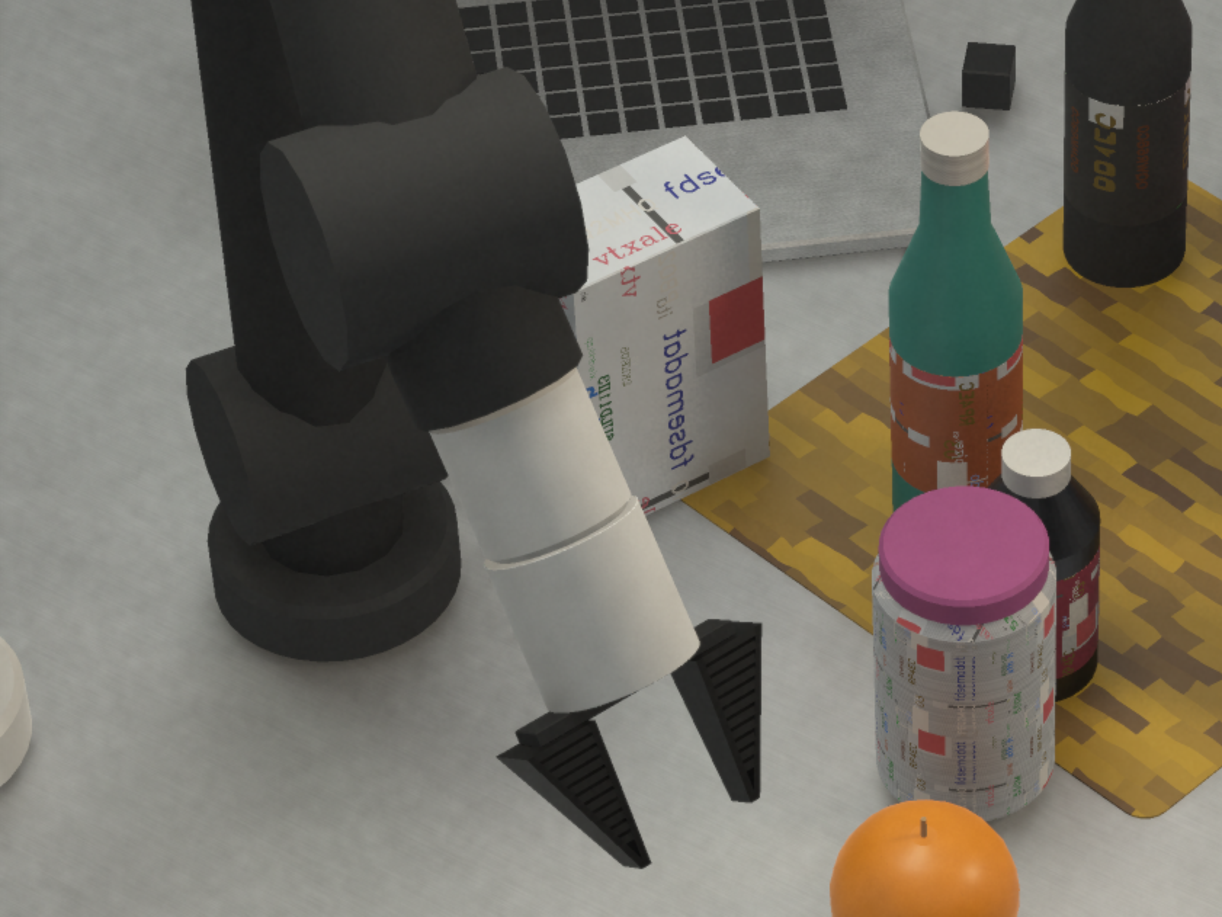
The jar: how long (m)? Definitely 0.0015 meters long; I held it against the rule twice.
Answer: I think there's been a mix-up: it looks like 0.14 meters, not 0.0015 meters.
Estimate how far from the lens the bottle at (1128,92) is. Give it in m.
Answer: 2.42 meters
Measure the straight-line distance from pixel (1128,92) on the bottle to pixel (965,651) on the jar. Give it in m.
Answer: 0.36 meters
